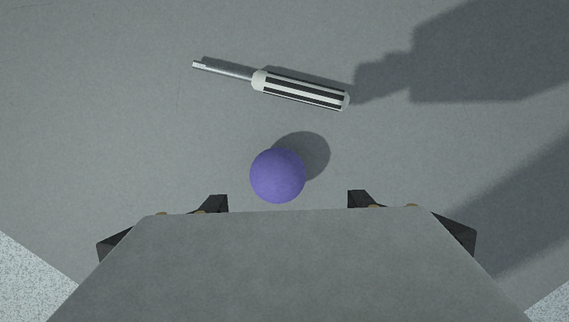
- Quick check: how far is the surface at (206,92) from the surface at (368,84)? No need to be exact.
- approx 13 cm
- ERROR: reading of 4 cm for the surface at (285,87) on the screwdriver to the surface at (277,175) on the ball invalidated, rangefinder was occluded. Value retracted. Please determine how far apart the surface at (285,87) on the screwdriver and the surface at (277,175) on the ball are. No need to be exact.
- The distance is about 6 cm.
